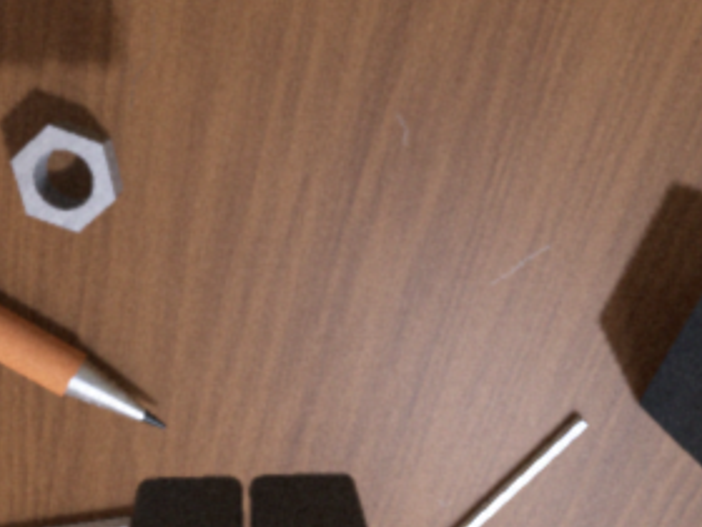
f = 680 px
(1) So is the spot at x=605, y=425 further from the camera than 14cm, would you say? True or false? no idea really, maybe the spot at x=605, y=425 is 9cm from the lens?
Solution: True
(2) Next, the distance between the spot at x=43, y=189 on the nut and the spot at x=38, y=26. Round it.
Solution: 3cm
